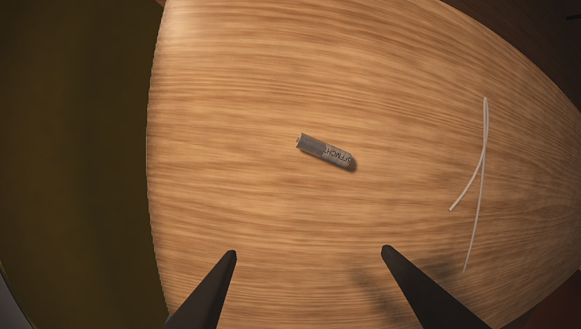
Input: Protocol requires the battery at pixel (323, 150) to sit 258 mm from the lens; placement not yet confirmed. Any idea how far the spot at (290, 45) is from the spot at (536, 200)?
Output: 507 mm
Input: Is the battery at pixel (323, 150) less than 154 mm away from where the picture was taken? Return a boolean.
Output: False
